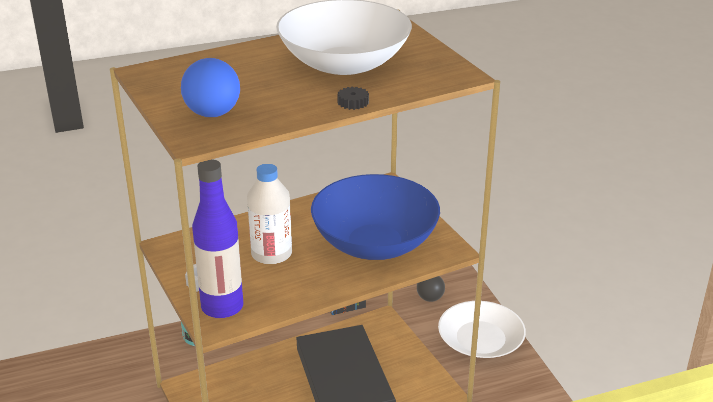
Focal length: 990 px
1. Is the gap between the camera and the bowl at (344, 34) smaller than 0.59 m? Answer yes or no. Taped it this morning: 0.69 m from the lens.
No.
